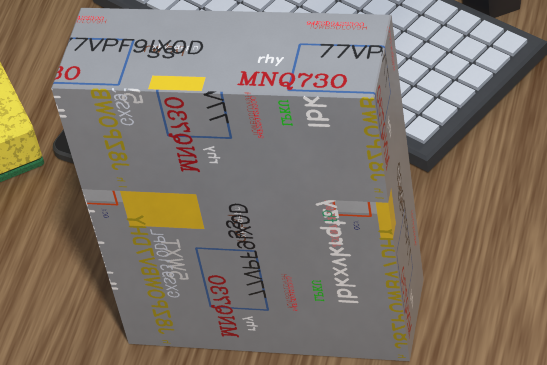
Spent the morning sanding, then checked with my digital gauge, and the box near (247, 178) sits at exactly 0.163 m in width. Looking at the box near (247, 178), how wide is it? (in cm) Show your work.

Actual span = 16.3 cm (from the question)
There's nothing to calculate: the width is 16.3 cm.
